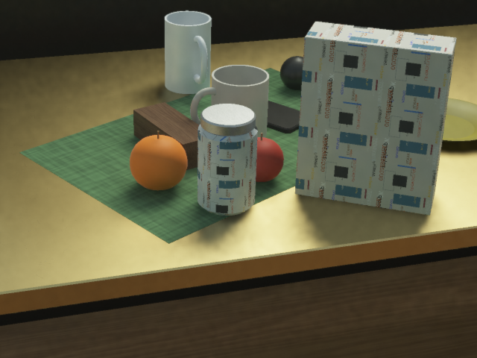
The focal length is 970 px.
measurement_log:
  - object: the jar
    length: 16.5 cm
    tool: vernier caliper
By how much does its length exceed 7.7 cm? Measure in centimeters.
That would be 8.8 cm.

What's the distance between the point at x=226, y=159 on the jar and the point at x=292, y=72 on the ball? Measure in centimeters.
Taking depth into account, the point at x=226, y=159 on the jar and the point at x=292, y=72 on the ball are 49.7 cm apart.

